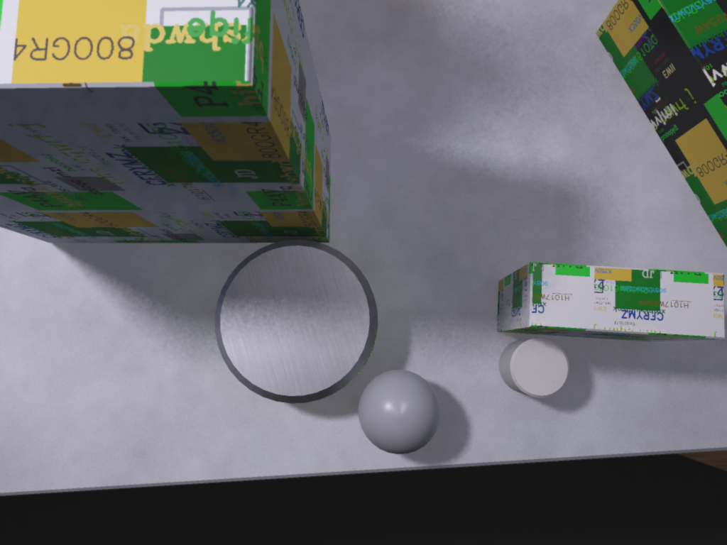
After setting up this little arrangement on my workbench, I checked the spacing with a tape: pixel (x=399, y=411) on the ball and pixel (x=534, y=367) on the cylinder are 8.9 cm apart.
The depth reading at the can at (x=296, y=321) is 34.9 cm.
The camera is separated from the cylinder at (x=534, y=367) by 34.6 cm.
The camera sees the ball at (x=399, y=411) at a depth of 33 cm.
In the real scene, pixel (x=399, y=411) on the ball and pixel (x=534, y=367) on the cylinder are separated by 8.9 cm, point to point.
